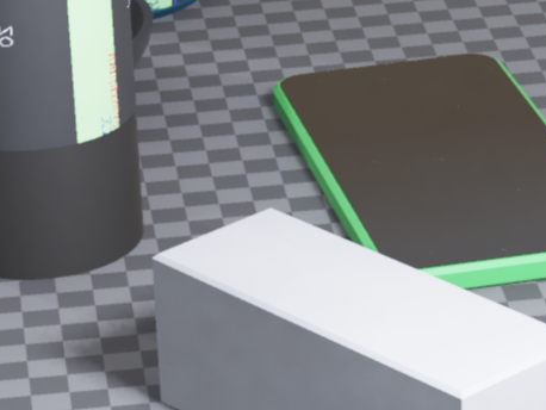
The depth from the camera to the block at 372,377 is 80.4 centimetres.
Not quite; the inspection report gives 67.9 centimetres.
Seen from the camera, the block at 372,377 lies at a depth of 67.9 centimetres.
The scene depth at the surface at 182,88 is 90.8 centimetres.
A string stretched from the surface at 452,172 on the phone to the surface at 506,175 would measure 1.4 centimetres.
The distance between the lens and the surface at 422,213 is 81 centimetres.
